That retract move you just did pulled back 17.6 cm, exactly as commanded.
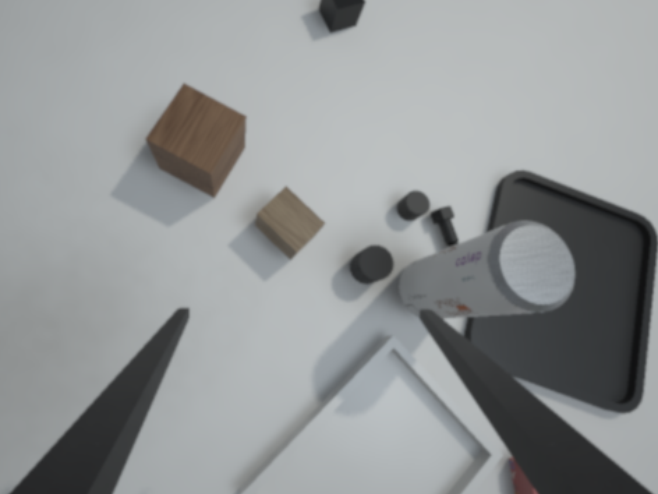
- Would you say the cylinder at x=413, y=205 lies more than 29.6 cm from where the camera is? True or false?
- true
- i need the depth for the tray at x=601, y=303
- 39.7 cm
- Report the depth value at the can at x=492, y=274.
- 23.1 cm
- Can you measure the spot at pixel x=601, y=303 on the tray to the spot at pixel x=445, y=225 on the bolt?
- 16.7 cm
